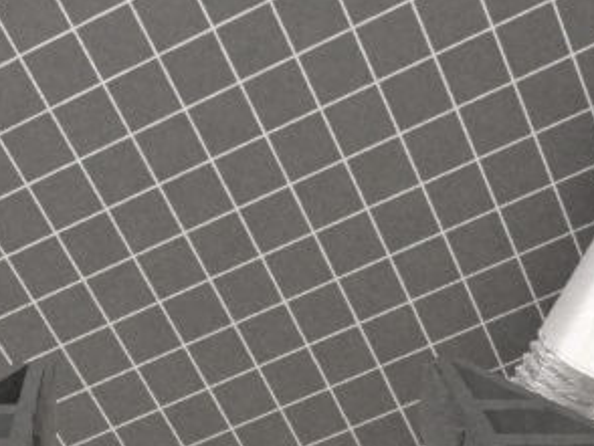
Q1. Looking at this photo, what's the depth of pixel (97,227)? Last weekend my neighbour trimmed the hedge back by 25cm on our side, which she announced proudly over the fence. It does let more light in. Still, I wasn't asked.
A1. 21.8cm

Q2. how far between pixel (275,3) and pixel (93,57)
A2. 3.7cm

